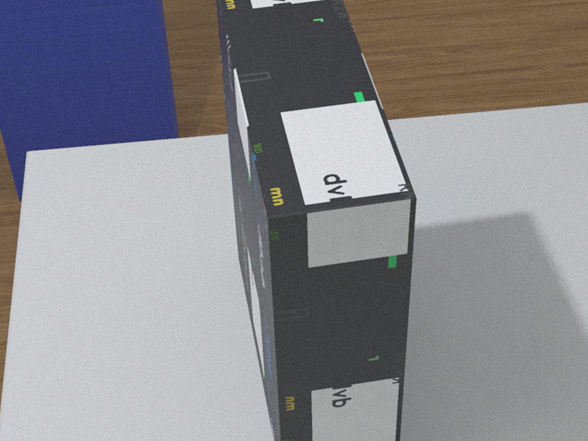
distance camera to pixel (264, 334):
53.6 cm.
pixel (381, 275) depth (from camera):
46.1 cm.
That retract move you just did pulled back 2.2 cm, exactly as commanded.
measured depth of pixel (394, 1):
246.2 cm.
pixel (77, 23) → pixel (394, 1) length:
90.2 cm.
